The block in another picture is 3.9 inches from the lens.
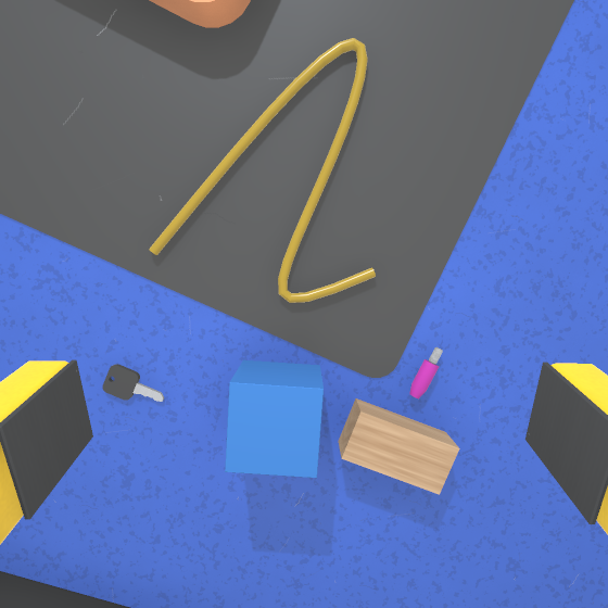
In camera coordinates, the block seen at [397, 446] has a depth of 10.1 inches.
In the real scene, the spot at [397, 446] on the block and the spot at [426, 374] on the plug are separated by 2 inches, point to point.
